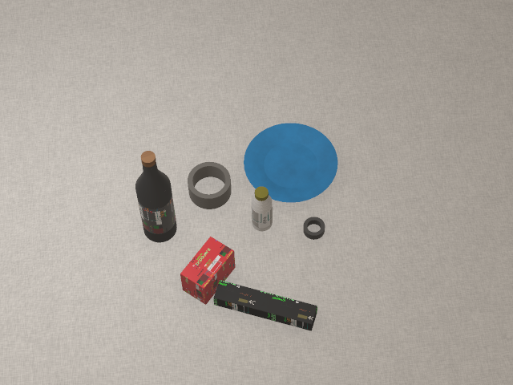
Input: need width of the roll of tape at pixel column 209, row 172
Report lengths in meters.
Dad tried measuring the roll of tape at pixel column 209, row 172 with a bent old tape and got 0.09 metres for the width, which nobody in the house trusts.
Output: 0.1 m.
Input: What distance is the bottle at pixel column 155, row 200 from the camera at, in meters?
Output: 2.55 m.
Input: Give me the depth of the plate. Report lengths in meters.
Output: 2.81 m.
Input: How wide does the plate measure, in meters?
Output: 0.22 m.
